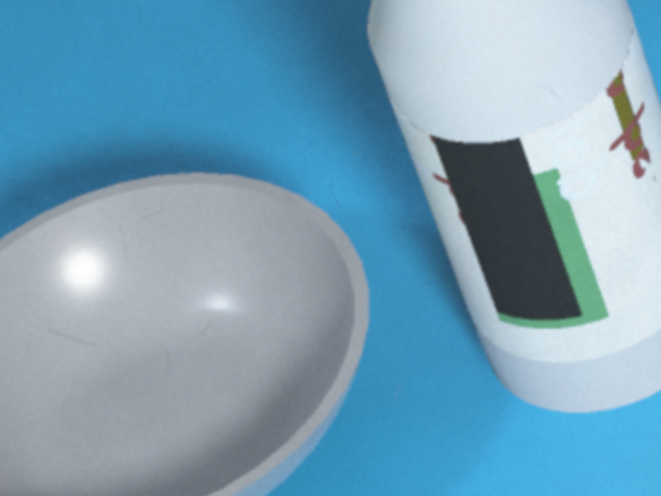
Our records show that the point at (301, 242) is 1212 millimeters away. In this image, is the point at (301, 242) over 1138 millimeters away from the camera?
Yes.

